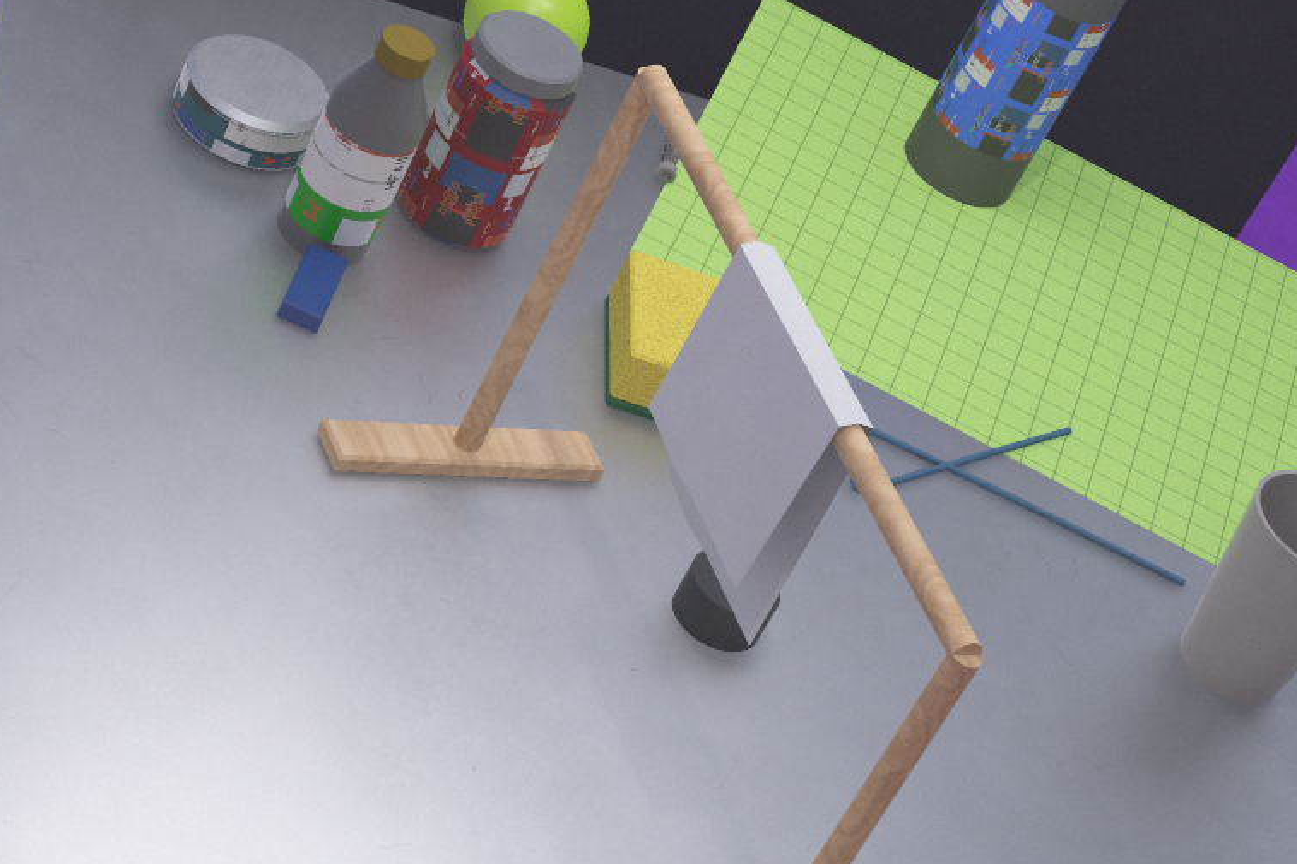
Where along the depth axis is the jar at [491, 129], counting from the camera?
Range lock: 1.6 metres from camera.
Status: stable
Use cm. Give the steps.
Distance ≈ 160.0 cm (your figure)
No estimate is needed, so the answer is 160.0 cm.
